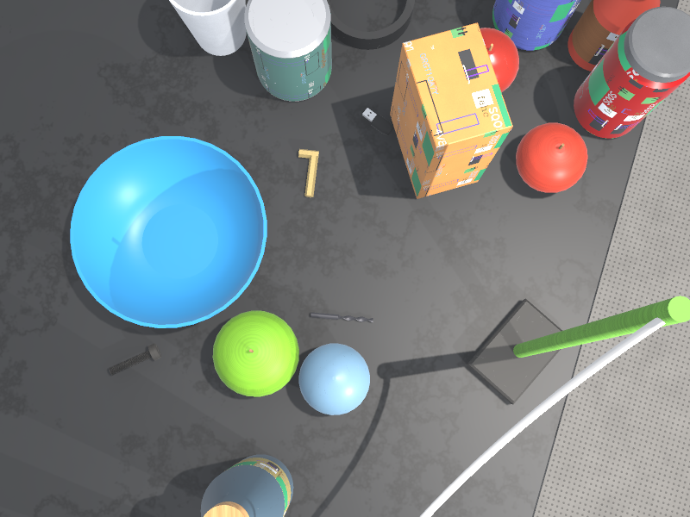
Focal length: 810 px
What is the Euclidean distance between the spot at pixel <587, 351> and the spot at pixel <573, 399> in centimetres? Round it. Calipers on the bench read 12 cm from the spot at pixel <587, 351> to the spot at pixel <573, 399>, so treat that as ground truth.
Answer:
It comes to 12 cm.
